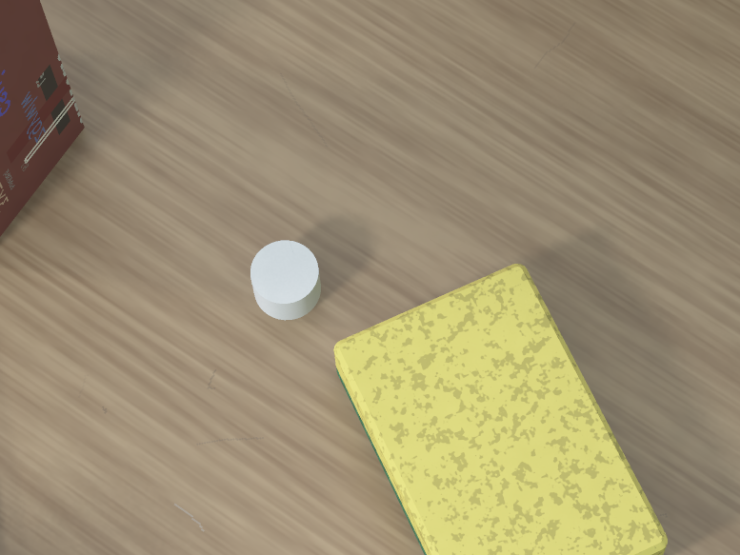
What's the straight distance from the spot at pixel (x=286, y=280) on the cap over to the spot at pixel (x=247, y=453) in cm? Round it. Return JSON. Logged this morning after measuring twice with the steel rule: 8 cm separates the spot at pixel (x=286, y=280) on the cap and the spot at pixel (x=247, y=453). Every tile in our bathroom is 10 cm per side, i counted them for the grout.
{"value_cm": 8}
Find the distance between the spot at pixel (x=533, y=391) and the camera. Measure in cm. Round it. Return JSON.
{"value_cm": 98}
